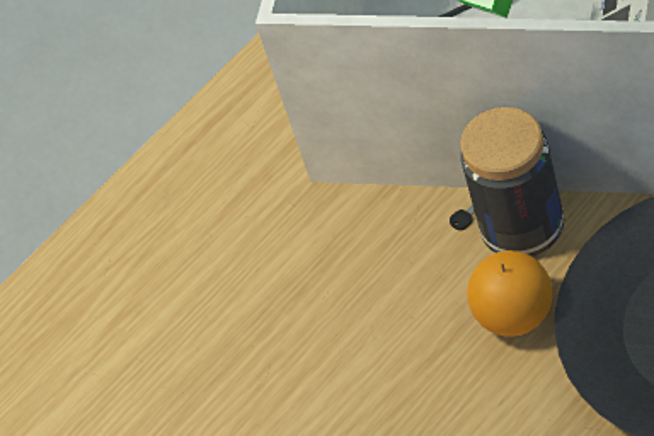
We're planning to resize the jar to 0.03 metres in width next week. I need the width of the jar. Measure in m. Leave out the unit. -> 0.07
